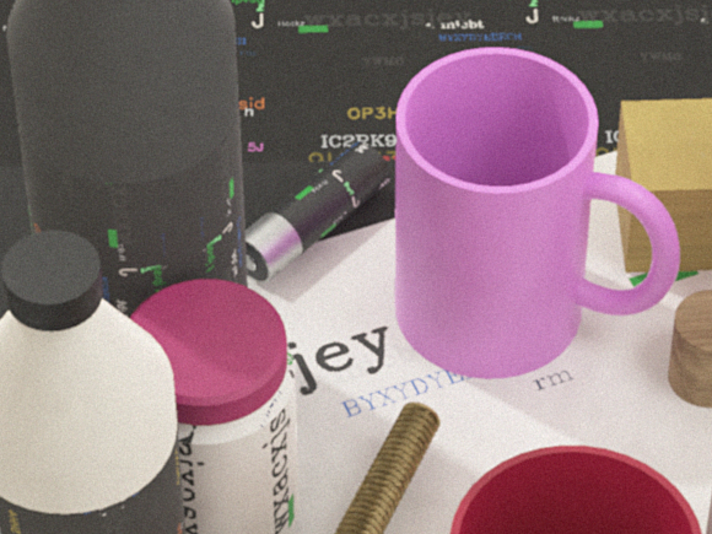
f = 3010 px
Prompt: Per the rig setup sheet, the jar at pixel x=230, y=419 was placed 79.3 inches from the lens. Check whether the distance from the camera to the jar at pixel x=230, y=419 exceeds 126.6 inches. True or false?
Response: false

